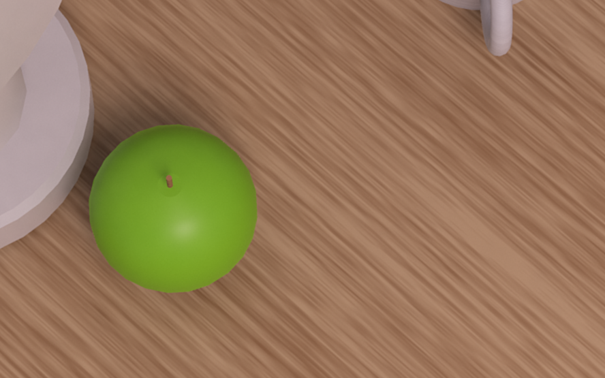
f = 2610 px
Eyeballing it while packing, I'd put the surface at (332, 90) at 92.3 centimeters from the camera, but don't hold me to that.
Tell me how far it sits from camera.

120.4 centimeters

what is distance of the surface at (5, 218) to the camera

115 centimeters

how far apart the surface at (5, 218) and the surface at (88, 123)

5.9 centimeters

